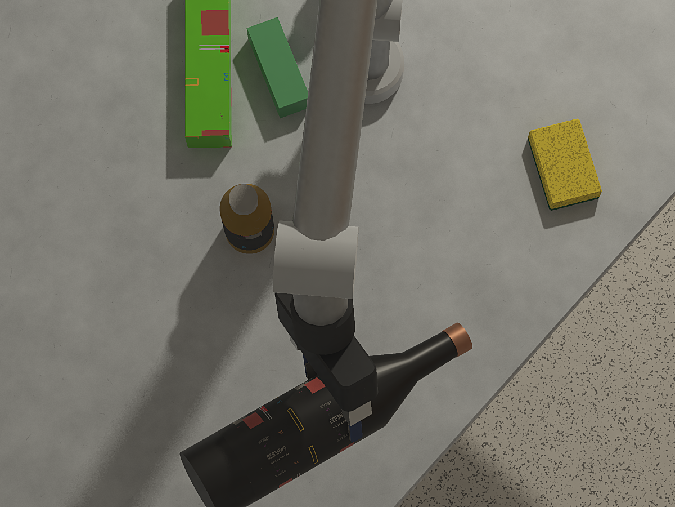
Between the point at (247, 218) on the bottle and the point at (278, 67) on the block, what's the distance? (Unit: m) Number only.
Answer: 0.21
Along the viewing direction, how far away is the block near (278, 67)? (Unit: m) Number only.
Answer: 2
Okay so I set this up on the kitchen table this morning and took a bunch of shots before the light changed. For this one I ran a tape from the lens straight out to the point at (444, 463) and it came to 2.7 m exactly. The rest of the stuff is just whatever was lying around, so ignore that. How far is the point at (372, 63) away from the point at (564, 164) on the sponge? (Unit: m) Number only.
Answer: 0.24
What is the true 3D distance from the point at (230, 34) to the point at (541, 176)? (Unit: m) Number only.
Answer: 0.39
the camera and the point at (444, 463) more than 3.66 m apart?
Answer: No.
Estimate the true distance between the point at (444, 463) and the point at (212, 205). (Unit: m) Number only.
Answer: 0.82
